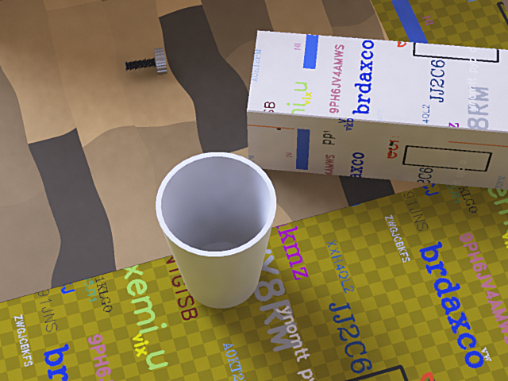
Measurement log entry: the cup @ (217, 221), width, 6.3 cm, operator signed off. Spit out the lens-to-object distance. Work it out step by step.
Physical size = 6.3 cm (as stated)
Edge pixels: (157, 214), (267, 241)
Apparent size = sqrt((267 - 157)^2 + (241 - 214)^2) = 113 px
Focal length: about 1180 px
Depth = focal length * physical size / apparent size = 1180 * 6.3 / 113 = 65.8 cm
